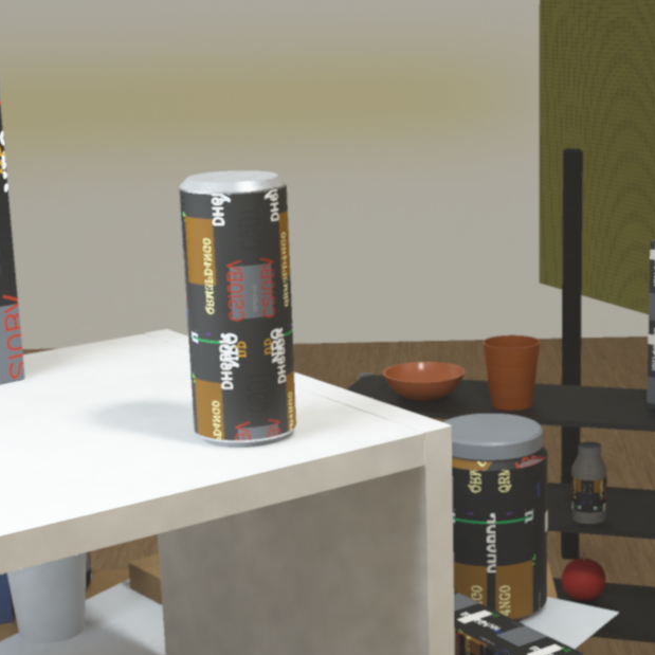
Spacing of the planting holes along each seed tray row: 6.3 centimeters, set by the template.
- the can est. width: 5.2 centimeters.
